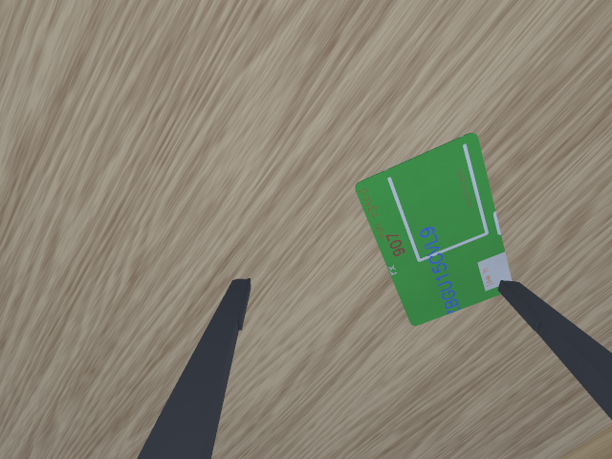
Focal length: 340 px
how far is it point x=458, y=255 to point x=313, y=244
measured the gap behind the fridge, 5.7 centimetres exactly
7 centimetres
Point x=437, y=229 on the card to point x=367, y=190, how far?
3.9 centimetres
